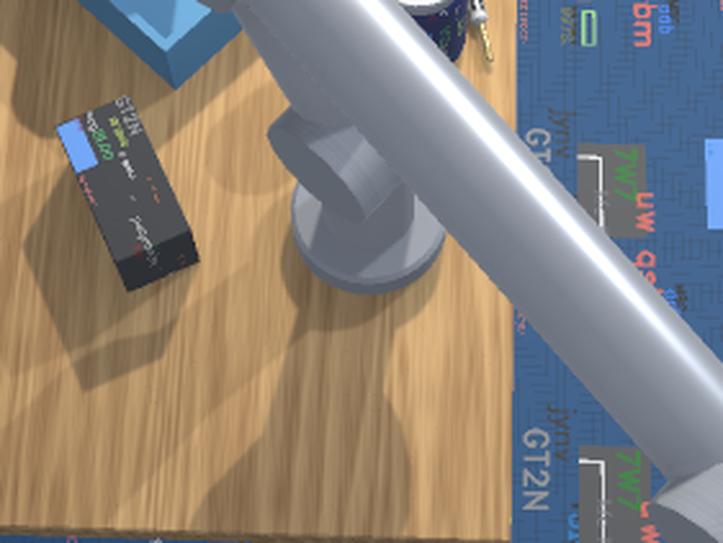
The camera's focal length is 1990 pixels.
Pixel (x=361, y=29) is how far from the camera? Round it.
Estimated at 1.2 m.
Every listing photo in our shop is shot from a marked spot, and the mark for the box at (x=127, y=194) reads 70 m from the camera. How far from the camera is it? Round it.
It looks closer to 1.6 m, so I'd double-check that 70 m.
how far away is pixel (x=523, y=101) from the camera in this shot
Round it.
I'd estimate 2.6 m.
